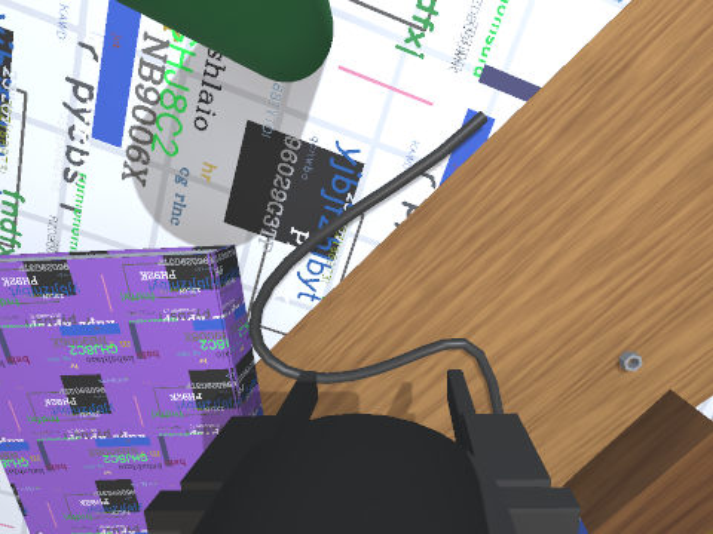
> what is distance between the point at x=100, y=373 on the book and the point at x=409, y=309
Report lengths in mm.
160
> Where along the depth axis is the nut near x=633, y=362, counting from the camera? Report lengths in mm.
168
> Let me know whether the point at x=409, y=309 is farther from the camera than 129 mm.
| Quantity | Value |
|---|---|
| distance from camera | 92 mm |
No.
